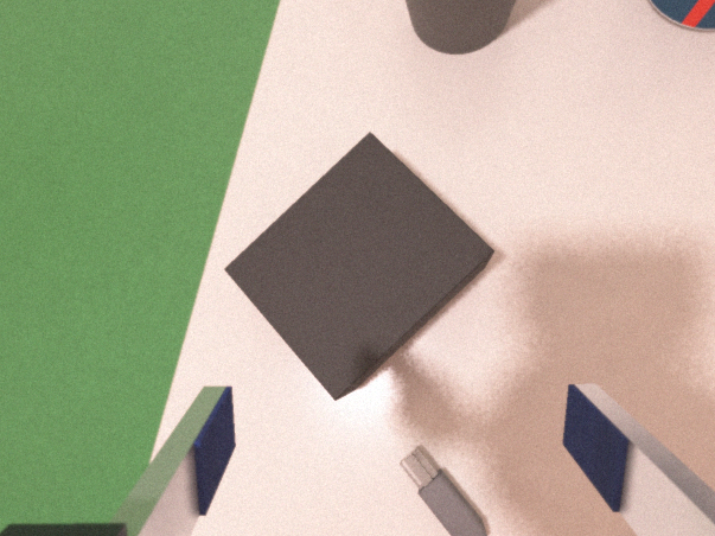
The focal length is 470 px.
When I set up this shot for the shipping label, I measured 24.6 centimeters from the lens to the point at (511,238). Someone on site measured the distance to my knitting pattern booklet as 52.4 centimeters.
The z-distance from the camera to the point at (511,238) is 24.6 centimeters.
